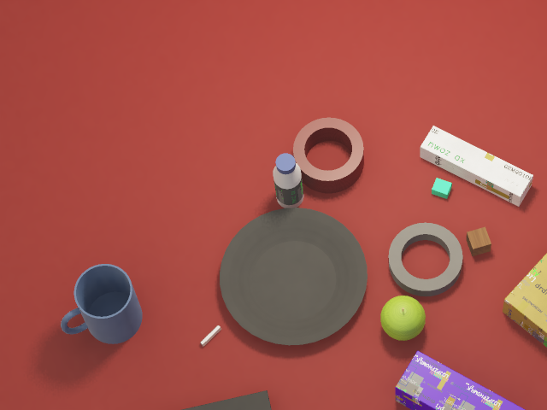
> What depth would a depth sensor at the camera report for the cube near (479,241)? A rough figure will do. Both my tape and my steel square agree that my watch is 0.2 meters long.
2.7 meters
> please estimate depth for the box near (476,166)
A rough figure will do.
2.7 meters
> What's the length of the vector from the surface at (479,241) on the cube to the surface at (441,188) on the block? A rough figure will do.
0.1 meters
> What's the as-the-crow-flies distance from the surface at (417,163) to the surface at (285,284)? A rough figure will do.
0.3 meters
